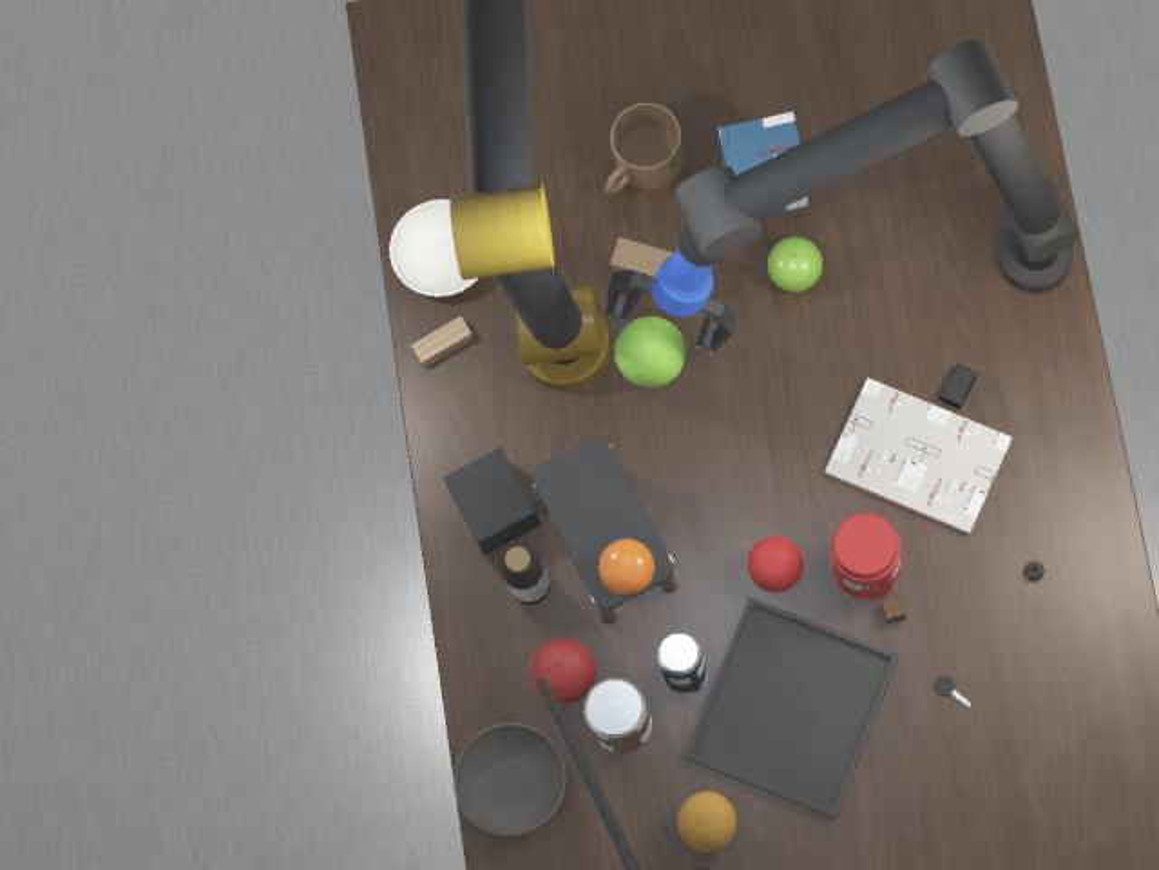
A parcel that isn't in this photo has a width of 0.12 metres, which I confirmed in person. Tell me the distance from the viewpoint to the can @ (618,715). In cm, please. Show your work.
Actual size ≈ 7.1 cm
Edges: (590, 728), (644, 702)
Size in the image = √((644 - 590)² + (728 - 702)²) = 60 px
Focal length ≈ 3110 px
Distance from the camera = focal length · actual size / size in the image = 3110 · 7.1 / 60 = 368.0 cm
